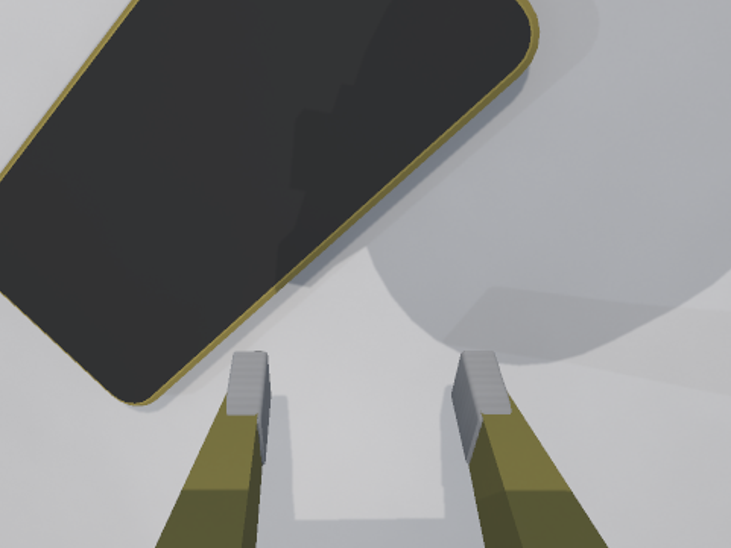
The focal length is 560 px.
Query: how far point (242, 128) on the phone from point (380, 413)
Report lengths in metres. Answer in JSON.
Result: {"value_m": 0.087}
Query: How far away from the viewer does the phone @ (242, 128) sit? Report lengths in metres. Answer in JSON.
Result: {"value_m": 0.129}
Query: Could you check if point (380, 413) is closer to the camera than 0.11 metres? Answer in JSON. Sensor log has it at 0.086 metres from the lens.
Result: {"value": true}
